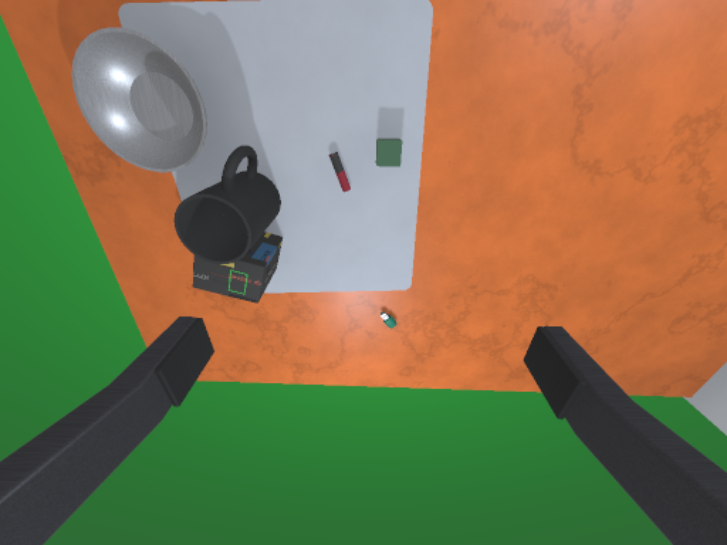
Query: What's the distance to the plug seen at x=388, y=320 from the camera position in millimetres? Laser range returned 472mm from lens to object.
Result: 472mm
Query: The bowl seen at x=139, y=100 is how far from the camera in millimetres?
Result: 320mm
